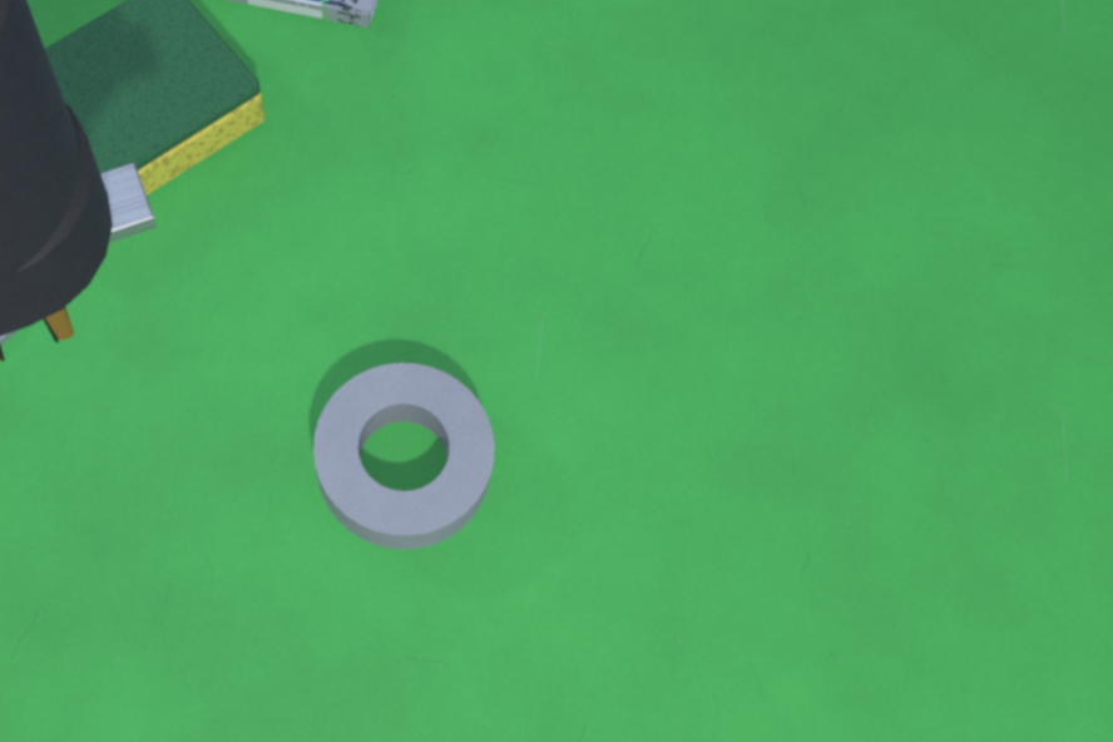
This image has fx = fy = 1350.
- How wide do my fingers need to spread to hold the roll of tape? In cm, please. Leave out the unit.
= 6.2
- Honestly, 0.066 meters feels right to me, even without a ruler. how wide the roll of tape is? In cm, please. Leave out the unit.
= 6.2
